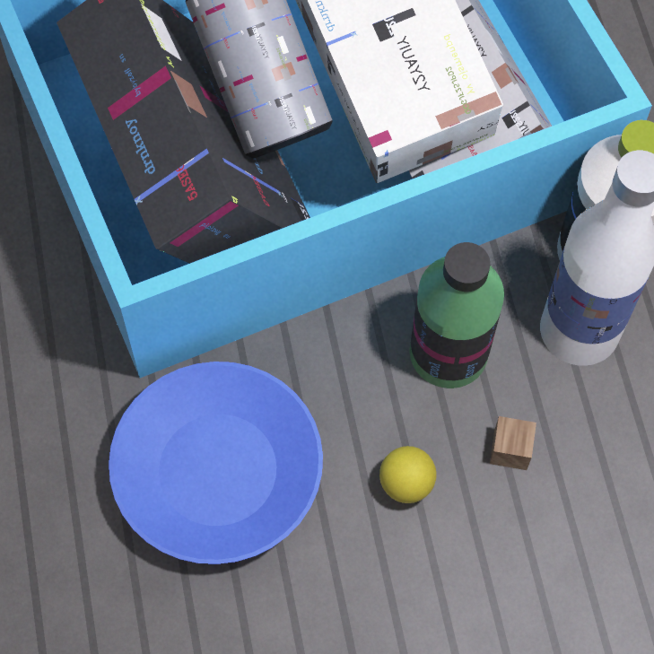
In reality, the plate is 14.8cm wide.
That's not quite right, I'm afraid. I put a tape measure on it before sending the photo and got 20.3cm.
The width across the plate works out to 20.3cm.
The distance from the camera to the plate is 145.4cm.
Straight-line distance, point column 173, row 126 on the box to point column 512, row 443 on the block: 44.1cm.
